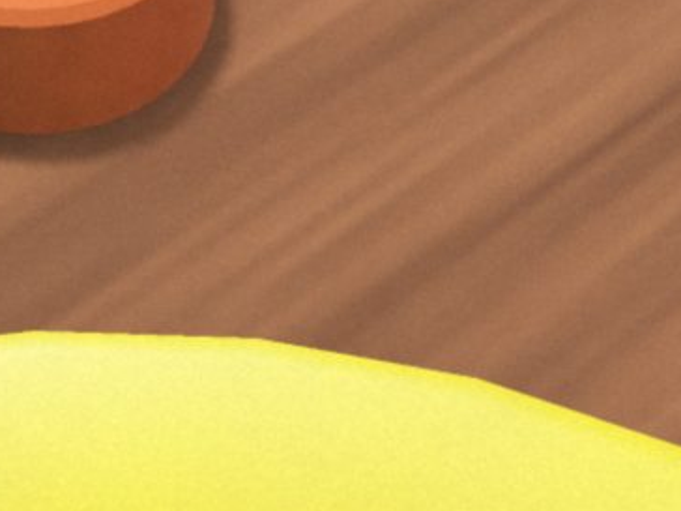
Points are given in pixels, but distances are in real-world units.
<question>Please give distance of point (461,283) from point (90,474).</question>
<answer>Around 6 cm</answer>
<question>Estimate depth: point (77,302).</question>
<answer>Around 28 cm</answer>
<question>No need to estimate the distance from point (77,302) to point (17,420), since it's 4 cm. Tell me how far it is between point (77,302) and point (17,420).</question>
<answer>4 cm</answer>
